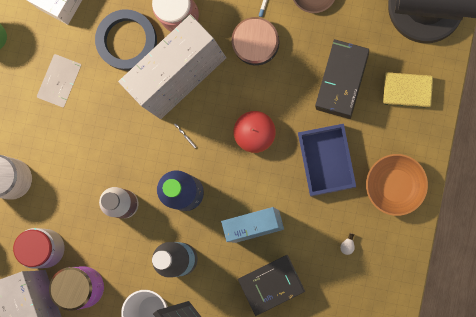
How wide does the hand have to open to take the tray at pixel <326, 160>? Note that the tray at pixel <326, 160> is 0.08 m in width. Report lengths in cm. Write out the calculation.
Physical span ≈ 8.0 cm (from the question)
No estimate is needed, so the answer is 8.0 cm.
